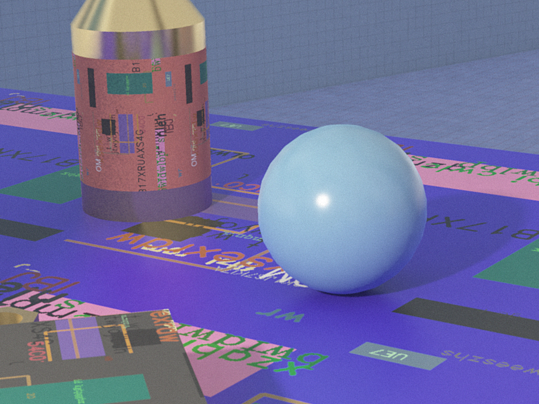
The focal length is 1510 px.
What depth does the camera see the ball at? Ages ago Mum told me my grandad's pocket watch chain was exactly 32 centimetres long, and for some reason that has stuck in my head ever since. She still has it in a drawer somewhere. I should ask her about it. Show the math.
Actual span: about 6.5 cm
Edges: (258, 209), (426, 209)
Apparent span = 426 - 258 = 168 px
Distance from the camera = focal length * actual span / apparent span = 1510 * 6.5 / 168 = 58.4 cm
